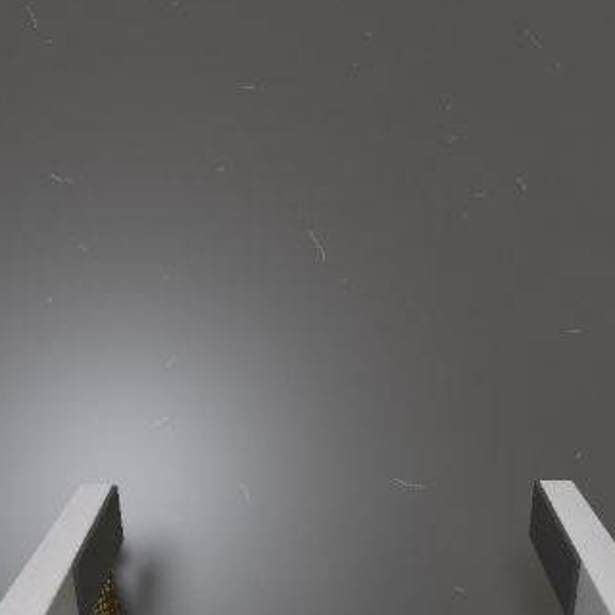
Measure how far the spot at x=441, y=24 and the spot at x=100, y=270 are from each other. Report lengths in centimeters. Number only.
18.5
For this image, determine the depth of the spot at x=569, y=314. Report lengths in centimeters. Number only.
21.5
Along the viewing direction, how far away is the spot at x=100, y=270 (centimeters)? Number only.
20.5
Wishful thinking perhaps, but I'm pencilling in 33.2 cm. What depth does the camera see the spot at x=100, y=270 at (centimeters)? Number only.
20.5
